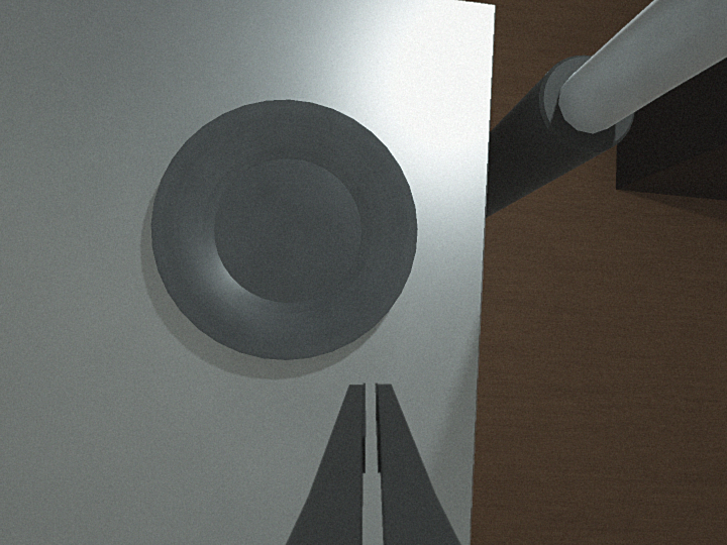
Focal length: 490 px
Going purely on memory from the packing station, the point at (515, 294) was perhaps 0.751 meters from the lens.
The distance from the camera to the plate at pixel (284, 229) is 0.414 meters.
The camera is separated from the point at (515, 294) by 1.418 meters.
